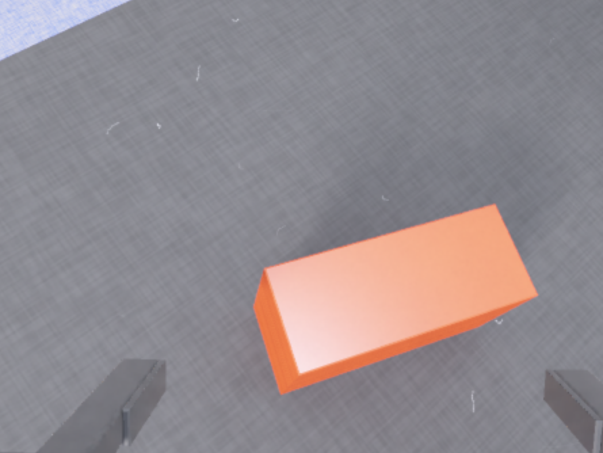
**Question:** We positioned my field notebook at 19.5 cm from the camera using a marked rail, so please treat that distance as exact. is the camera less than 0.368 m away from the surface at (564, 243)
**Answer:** Yes

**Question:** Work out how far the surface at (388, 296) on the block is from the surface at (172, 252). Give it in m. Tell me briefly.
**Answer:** Estimated: 0.103 m.

